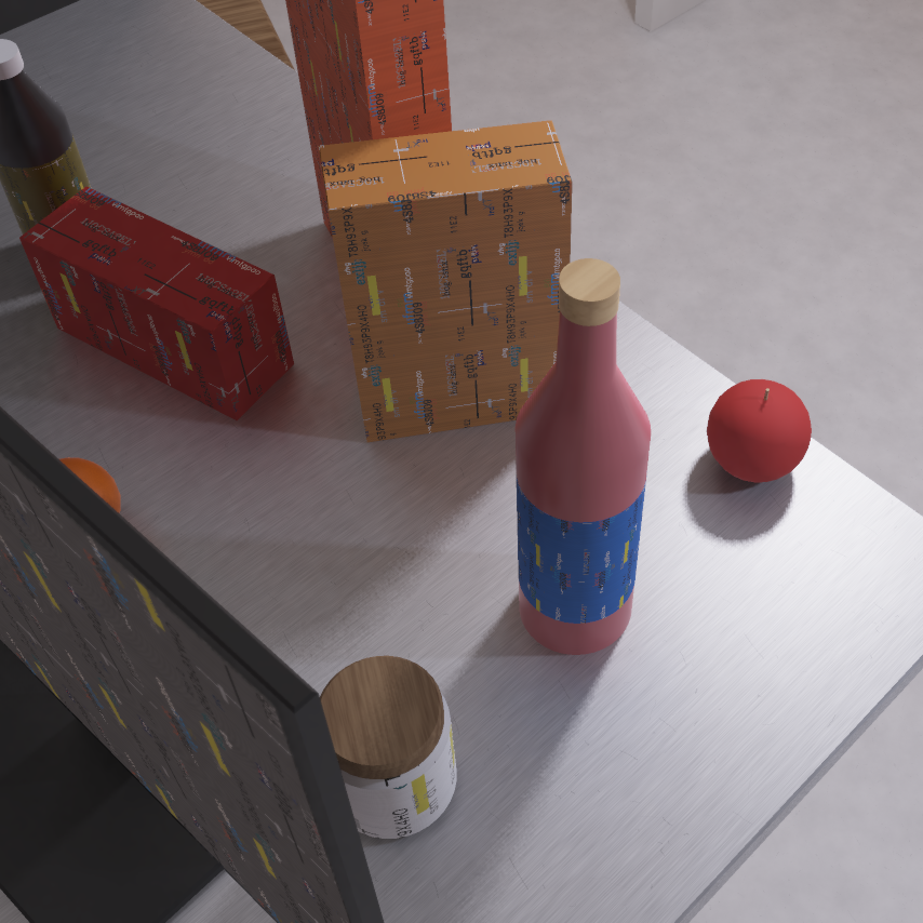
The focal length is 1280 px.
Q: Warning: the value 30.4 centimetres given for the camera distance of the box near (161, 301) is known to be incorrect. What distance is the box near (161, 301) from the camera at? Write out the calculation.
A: Real span: about 20.7 cm
Edge pixels: (28, 230), (291, 366)
Span in the image = sqrt((291 - 28)^2 + (366 - 230)^2) = 296 px
Depth = focal length * real span / span in the image = 1280 * 20.7 / 296 = 89.5 cm
